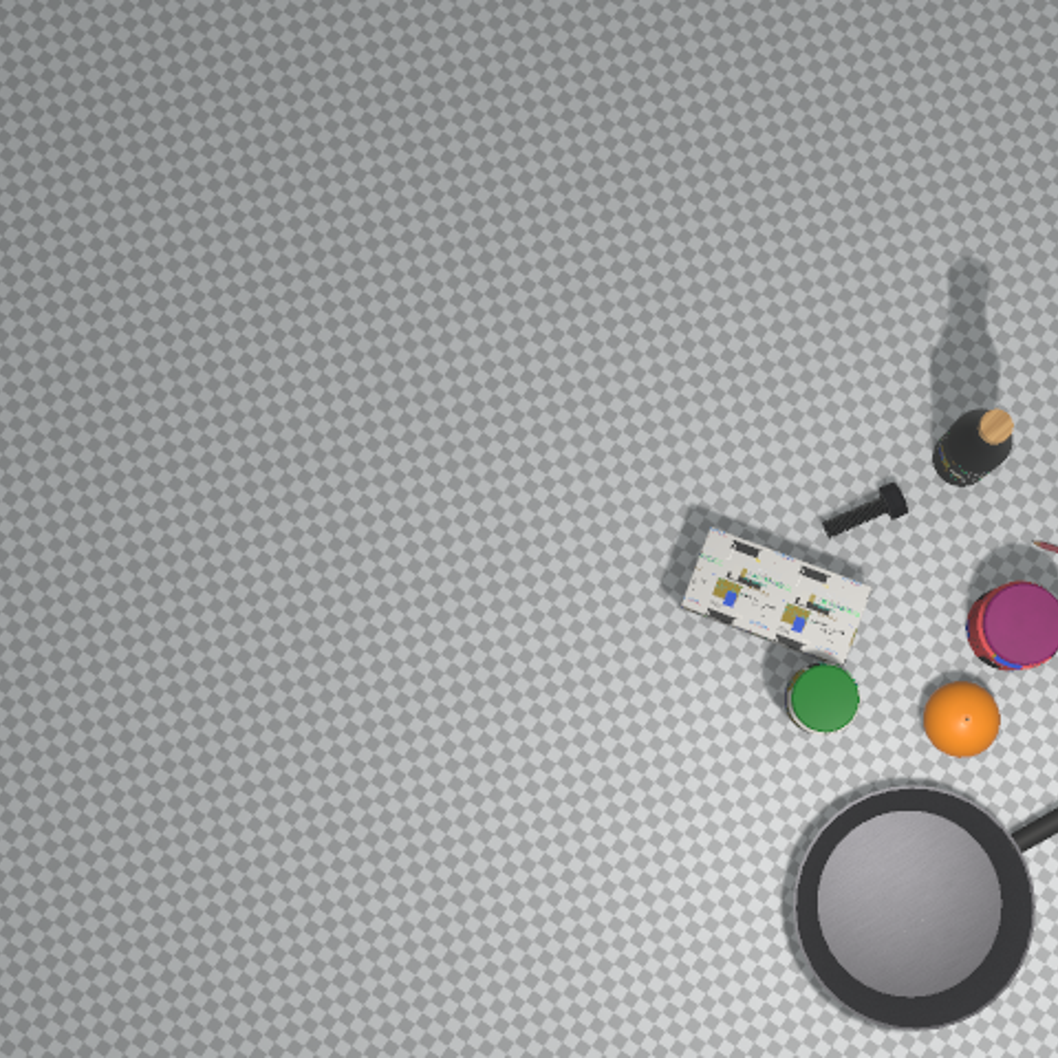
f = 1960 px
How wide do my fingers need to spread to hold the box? Just about 0.3 ft.
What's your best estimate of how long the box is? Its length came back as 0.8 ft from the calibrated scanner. It's 0.8 ft long.
